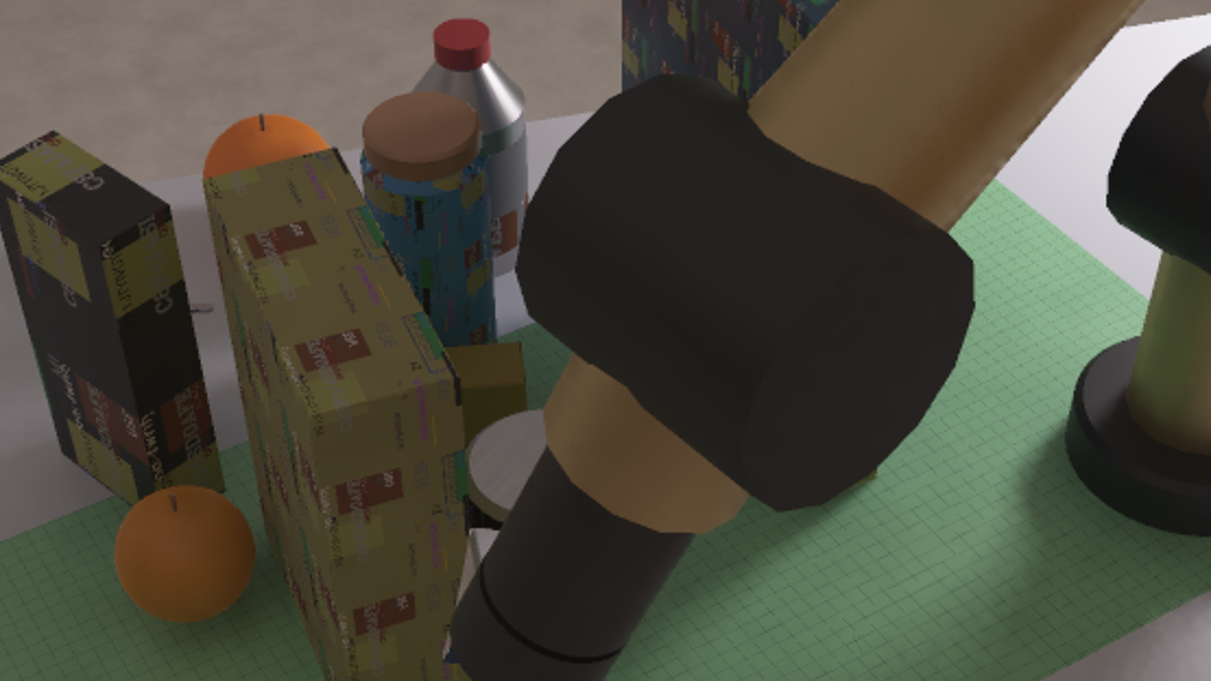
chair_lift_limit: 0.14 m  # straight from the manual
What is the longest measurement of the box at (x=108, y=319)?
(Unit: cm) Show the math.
Distance ≈ 95.6 cm
Edge pixels: (62, 135), (159, 489)
Apparent size = √((159 − 62)² + (489 − 135)²) = 367 px
Focal length ≈ 2020 px
Physical size = distance × apparent size / focal length = 95.6 × 367 / 2020 = 17.4 cm
